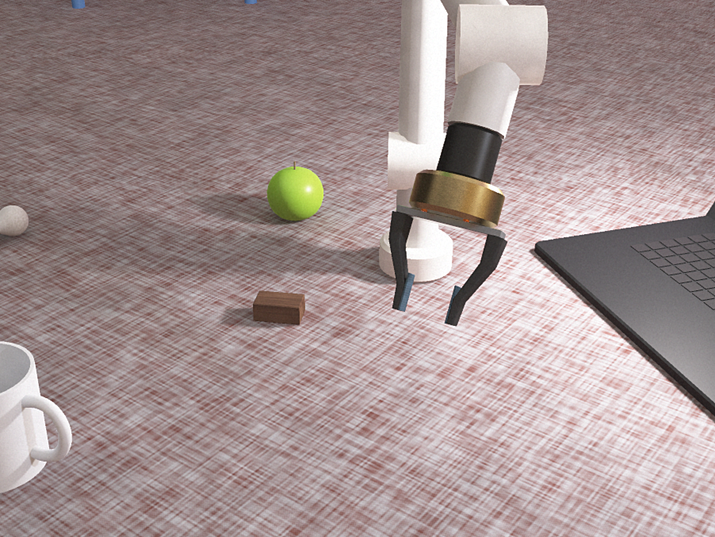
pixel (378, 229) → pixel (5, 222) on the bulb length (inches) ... 17.1
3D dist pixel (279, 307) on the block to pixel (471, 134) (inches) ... 12.3
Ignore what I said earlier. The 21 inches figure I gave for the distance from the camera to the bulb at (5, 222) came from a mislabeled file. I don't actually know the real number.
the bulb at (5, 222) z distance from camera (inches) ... 44.4
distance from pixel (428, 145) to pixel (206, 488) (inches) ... 16.8
